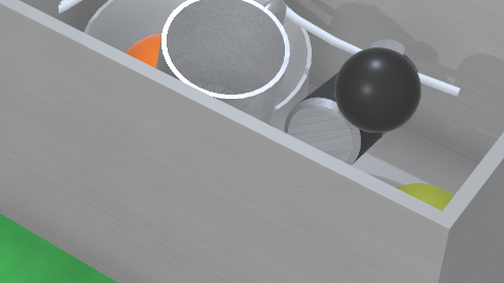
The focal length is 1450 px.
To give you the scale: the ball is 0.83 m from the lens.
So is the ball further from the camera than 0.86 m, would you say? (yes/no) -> no
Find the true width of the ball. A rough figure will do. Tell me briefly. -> 0.05 m
